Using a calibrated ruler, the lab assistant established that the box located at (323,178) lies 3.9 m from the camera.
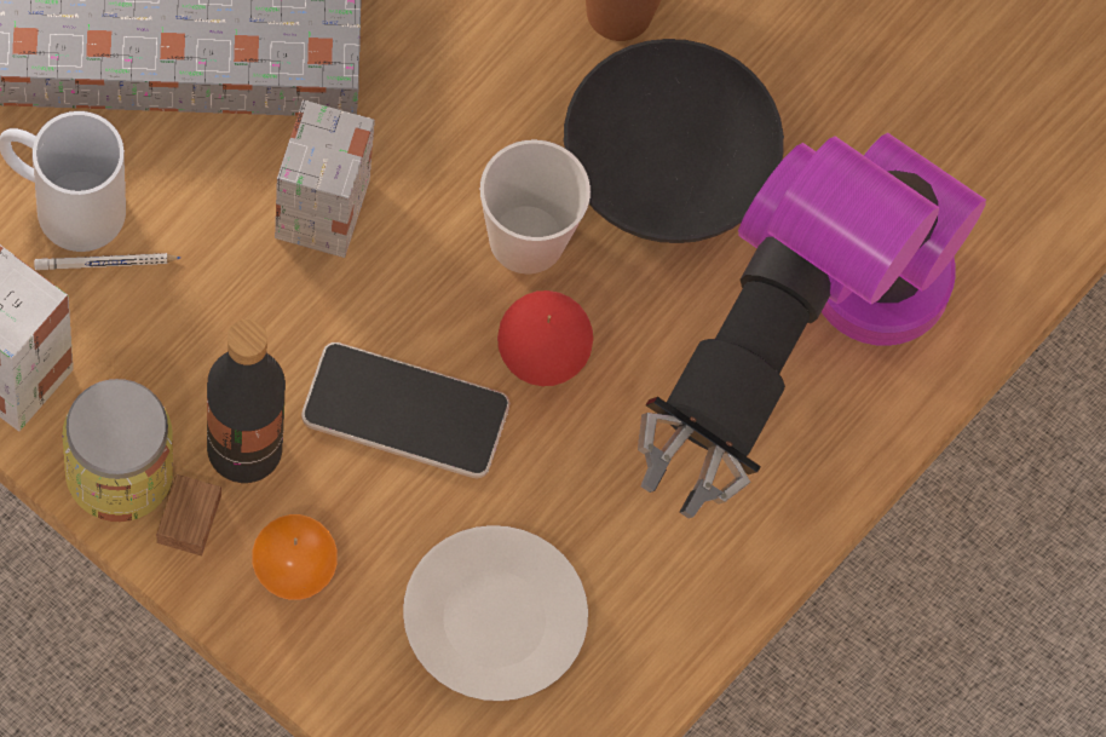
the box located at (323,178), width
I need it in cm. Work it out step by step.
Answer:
Distance = 390.0 cm (from the question)
Edges: (280, 166), (365, 190)
Span in pixels = sqrt((365 - 280)**2 + (190 - 166)**2) = 88 px
Focal length ~ 4700 px
Actual span = distance * span in pixels / focal length = 390.0 * 88 / 4700 = 7.3 cm
